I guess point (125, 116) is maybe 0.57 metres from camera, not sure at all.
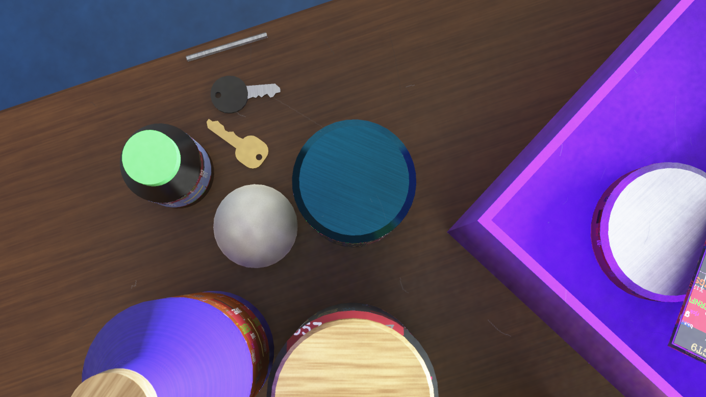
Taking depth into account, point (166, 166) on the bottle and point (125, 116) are 0.12 metres apart.
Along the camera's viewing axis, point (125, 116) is 0.7 metres out.
